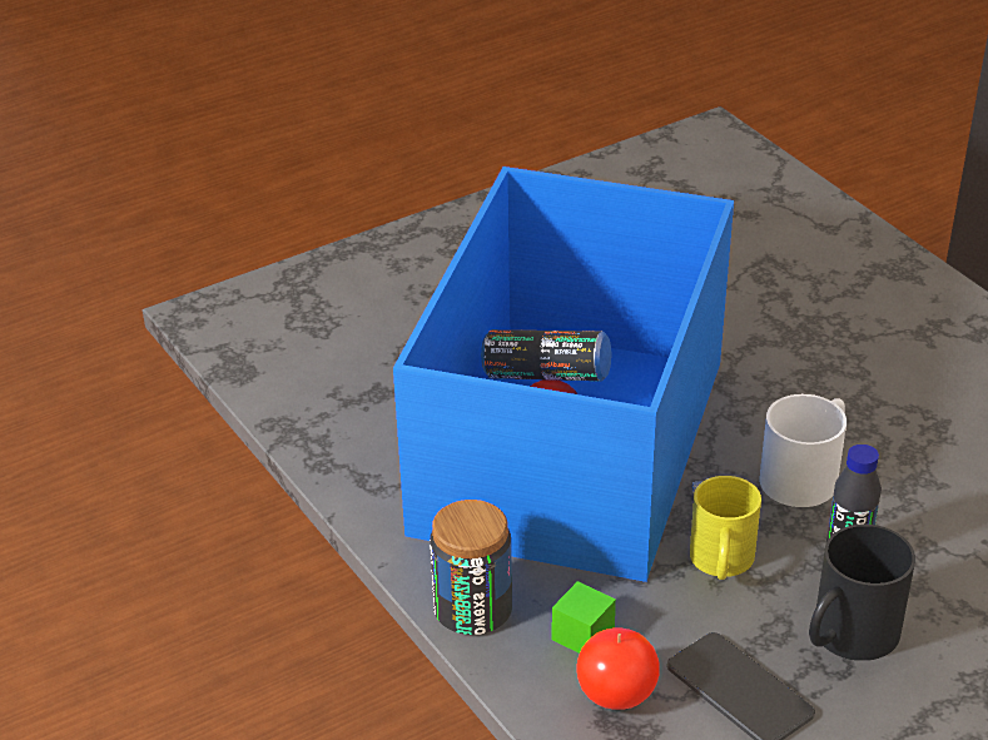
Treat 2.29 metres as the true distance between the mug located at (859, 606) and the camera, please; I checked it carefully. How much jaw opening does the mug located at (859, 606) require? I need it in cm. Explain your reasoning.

Depth ≈ 229.0 cm (your figure)
Opposite edges: (820, 583), (906, 600)
Apparent size = √((906 - 820)² + (600 - 583)²) = 88 px
Focal length ≈ 1830 px
Actual size = depth × apparent size / focal length = 229.0 × 88 / 1830 = 11.0 cm
